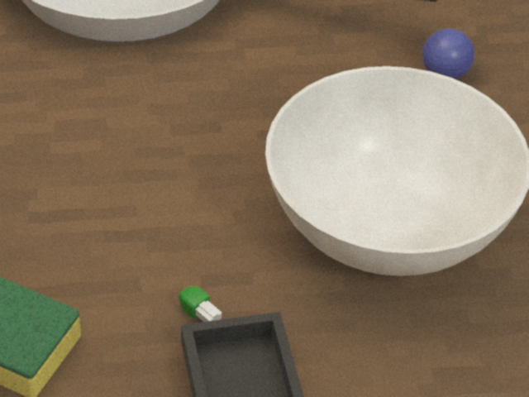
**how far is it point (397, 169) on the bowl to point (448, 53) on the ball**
11.9 centimeters

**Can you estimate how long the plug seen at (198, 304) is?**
3.2 centimeters

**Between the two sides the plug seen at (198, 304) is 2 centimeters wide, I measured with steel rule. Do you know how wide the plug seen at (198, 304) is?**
2 centimeters

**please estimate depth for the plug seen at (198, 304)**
113.4 centimeters

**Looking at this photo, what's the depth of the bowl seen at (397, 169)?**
123.6 centimeters

